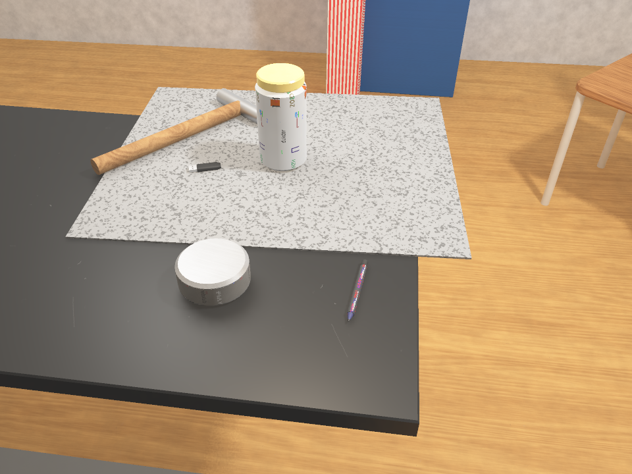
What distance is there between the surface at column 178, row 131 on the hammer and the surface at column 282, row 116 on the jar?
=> around 20.2cm
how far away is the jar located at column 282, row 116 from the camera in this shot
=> around 79.3cm
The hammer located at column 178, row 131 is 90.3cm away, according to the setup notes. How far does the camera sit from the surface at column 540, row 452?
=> around 132.8cm
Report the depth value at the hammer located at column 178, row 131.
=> 90.3cm
